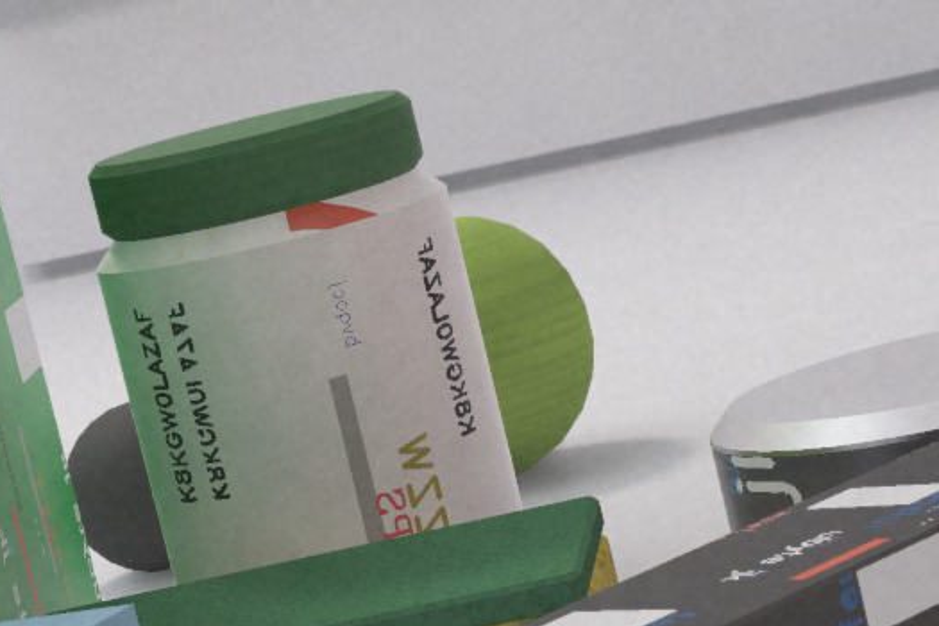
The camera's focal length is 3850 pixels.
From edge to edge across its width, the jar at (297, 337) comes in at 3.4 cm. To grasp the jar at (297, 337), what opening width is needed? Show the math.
True size = 3.4 cm (from the question)
So the width is 3.4 cm.
